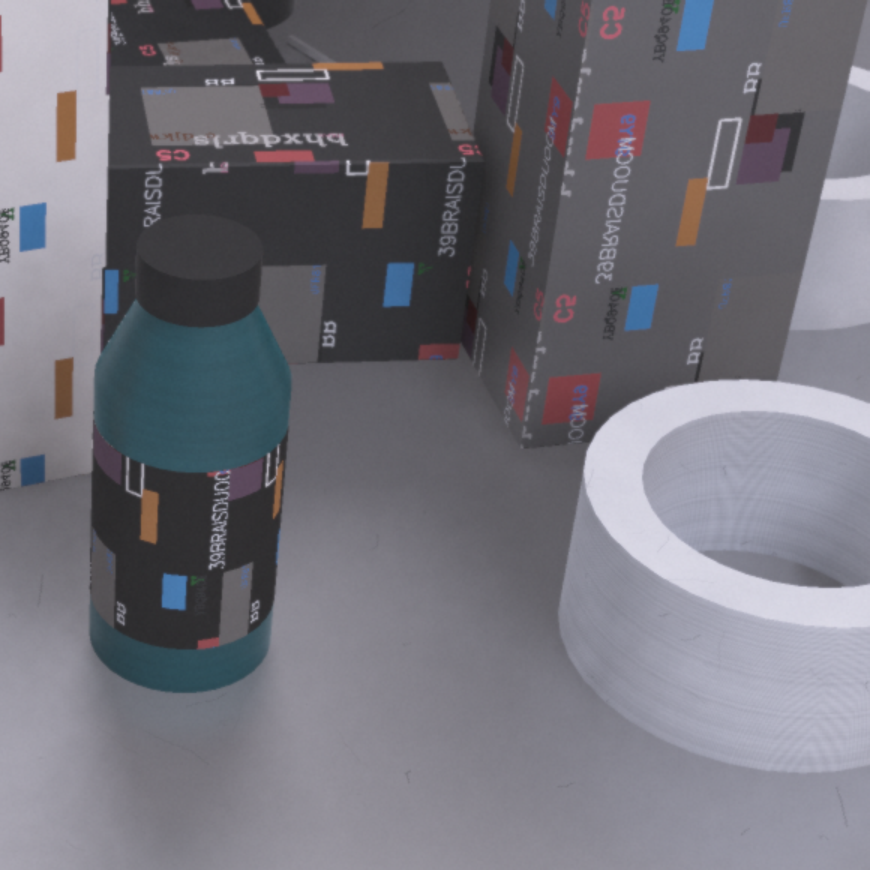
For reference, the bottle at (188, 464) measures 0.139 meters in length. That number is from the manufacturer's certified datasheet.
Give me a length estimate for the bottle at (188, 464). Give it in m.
0.139 meters.
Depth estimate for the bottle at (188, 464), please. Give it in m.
0.617 meters.
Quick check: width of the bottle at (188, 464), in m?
0.052 meters.
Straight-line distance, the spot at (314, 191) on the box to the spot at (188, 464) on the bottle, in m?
0.178 meters.
